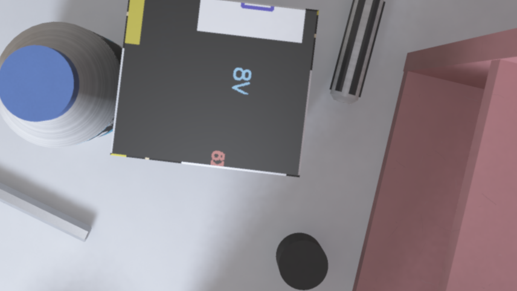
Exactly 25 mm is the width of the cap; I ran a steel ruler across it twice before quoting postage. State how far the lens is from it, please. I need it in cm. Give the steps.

Real size = 2.5 cm (your figure)
Endpoints: (280, 272), (323, 250)
Apparent size = √((323 - 280)² + (272 - 250)²) = 48 px
Focal length ≈ 860 px
Distance from the camera = focal length · real size / apparent size = 860 · 2.5 / 48 = 44.8 cm
